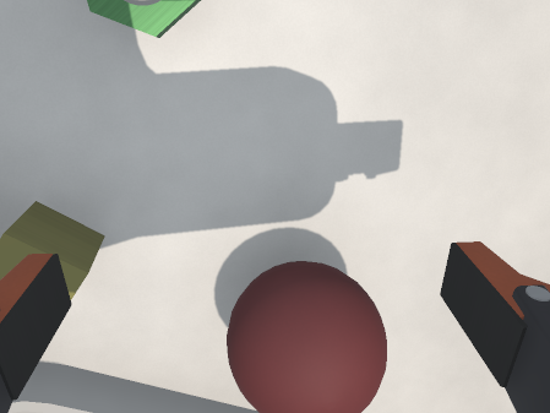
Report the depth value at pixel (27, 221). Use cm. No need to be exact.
Roughly 15 cm
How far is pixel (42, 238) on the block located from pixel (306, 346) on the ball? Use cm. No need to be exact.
Roughly 11 cm
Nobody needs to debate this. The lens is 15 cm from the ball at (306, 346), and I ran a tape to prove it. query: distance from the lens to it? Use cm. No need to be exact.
15 cm
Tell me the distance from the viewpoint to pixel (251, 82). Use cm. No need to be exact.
Roughly 17 cm
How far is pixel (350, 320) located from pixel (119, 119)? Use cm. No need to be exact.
Roughly 13 cm
